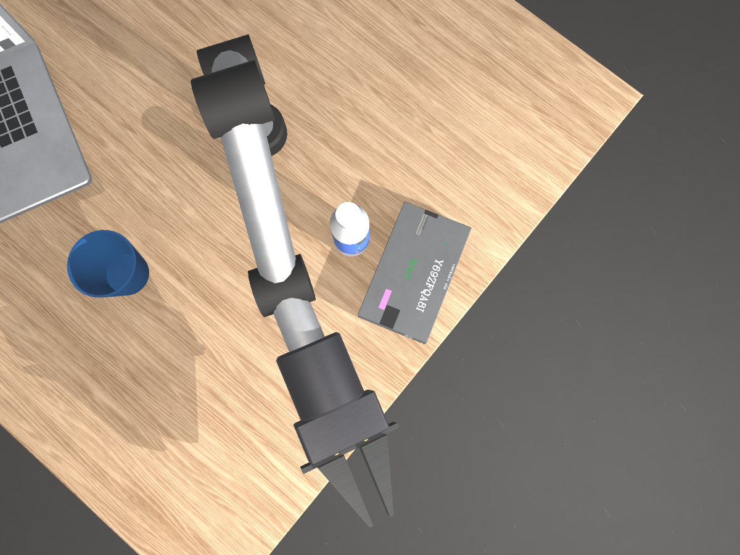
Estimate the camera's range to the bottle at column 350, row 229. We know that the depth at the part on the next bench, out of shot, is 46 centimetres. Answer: 69.5 centimetres
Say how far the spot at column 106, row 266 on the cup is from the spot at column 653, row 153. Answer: 136.6 centimetres
